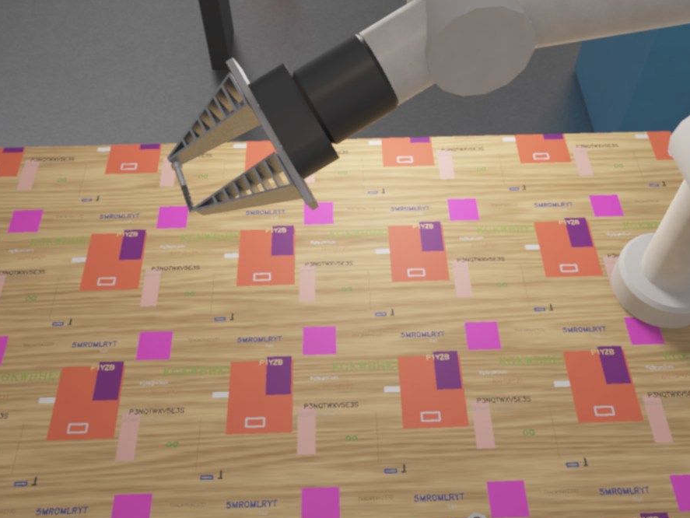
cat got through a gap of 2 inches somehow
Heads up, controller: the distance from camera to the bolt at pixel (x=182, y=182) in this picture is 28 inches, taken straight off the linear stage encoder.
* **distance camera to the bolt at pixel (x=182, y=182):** 28 inches
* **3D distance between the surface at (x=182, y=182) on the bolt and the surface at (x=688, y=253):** 23 inches
